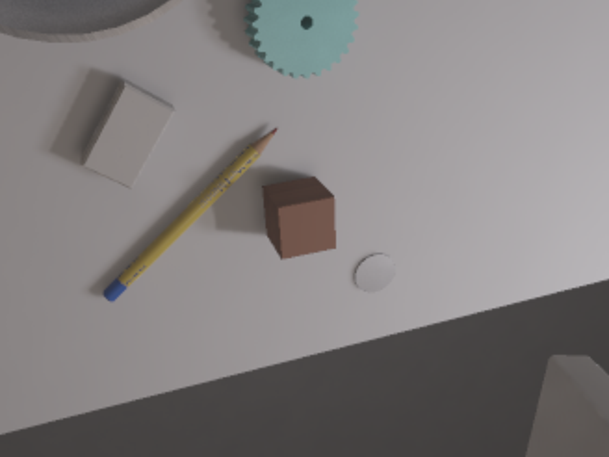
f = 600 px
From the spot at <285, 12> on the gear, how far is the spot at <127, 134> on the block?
8.8cm

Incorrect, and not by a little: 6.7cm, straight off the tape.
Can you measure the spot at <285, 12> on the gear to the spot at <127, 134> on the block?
6.7cm

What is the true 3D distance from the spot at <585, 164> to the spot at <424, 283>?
8.9cm

